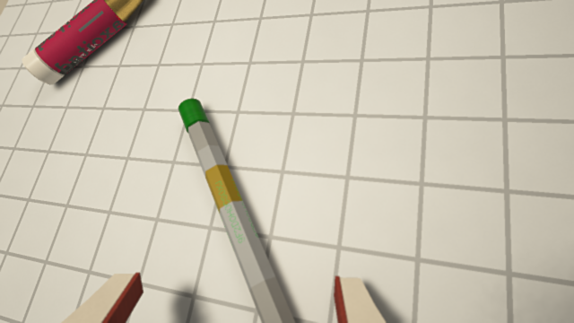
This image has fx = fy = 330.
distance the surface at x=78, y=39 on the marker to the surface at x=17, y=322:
5.6 inches
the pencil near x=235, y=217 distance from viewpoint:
4.9 inches
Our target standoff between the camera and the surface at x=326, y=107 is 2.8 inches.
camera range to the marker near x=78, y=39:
7.1 inches
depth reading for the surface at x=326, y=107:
5.6 inches
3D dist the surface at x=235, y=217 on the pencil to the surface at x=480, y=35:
4.7 inches
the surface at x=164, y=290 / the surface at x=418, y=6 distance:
6.3 inches
